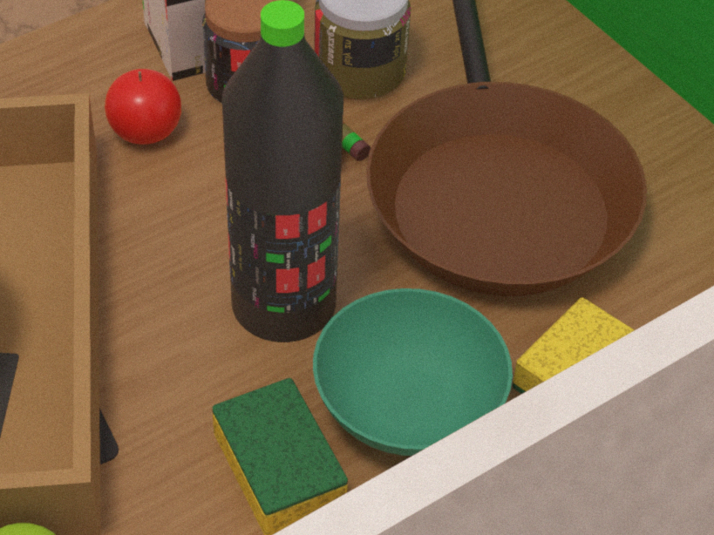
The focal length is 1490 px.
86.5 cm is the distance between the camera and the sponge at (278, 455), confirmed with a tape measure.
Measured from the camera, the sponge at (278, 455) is 86.5 cm away.
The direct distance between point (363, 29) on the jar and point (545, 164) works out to 15.9 cm.
